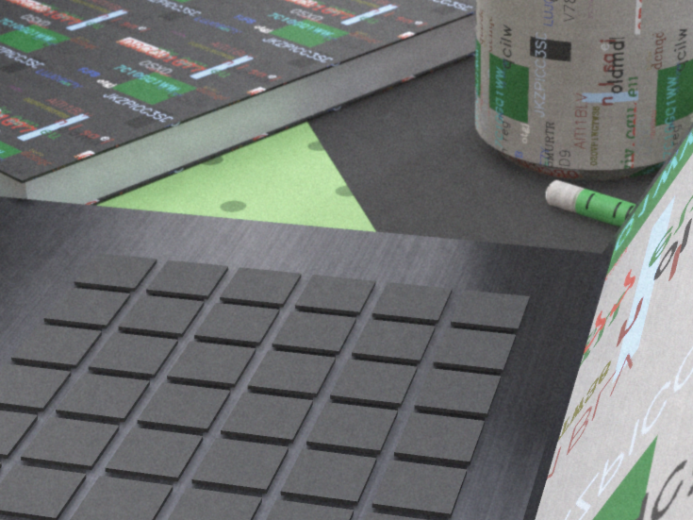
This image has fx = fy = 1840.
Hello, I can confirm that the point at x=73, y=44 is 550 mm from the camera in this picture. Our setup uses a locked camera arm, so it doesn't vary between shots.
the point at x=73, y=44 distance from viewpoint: 550 mm
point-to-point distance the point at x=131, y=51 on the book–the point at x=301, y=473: 227 mm
